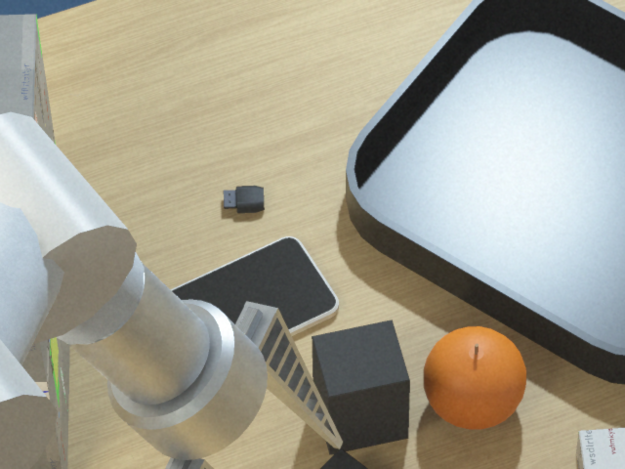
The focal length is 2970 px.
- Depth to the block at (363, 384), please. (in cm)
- 191 centimeters
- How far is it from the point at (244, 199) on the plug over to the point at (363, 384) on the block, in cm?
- 22 centimeters
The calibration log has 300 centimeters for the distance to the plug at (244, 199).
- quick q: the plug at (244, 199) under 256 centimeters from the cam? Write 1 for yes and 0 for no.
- 0
